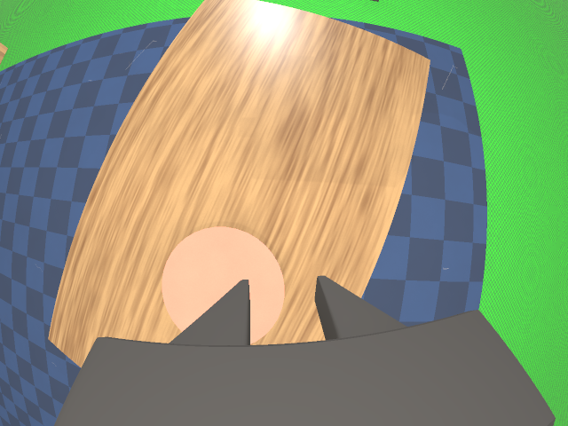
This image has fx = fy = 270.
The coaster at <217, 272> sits 18 centimetres from the camera.
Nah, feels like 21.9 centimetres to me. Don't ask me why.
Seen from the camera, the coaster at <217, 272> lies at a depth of 18 centimetres.
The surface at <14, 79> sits 21 centimetres from the camera.
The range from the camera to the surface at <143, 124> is 19.7 centimetres.
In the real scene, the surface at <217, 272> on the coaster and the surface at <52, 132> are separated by 23 centimetres, point to point.
